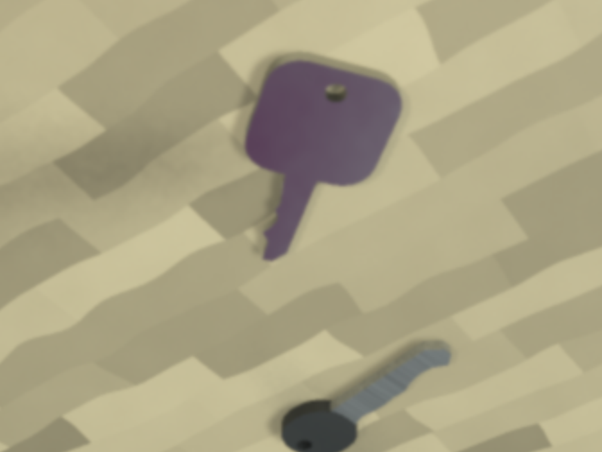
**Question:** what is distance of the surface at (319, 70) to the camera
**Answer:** About 6.4 inches.

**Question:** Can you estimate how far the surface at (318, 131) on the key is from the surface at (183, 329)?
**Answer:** About 2.5 inches.

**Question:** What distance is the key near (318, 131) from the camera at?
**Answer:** About 6.8 inches.

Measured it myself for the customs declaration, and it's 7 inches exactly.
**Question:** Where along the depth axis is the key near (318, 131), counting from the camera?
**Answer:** 7 inches.

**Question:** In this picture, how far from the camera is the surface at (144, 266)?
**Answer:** About 8.1 inches.

